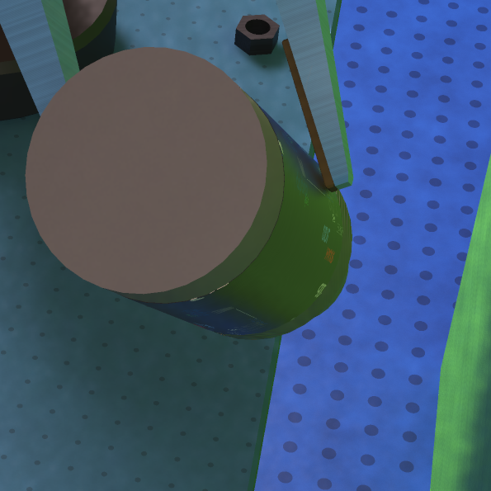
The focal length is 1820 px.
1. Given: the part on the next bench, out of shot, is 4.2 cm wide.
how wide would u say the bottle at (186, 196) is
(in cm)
4.4 cm
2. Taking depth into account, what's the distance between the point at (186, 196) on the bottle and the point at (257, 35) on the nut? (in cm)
57.6 cm
